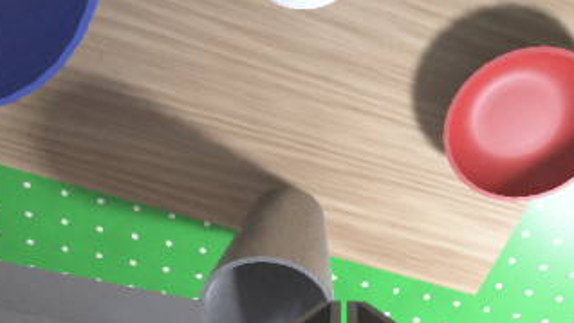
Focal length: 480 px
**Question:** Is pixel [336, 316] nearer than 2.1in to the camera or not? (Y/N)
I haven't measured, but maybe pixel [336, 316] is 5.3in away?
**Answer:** N

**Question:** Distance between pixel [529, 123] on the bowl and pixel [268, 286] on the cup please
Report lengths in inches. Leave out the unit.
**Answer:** 6.9

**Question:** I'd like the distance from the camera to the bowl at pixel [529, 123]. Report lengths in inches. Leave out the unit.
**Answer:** 9.9

